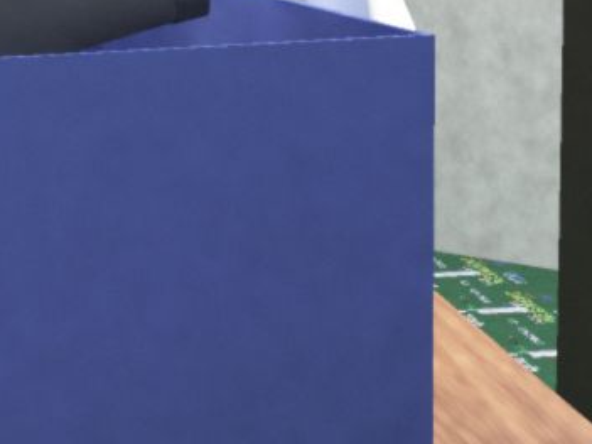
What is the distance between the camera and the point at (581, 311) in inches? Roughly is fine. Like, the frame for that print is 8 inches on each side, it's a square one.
64 inches
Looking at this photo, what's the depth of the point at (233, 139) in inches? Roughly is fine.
35 inches
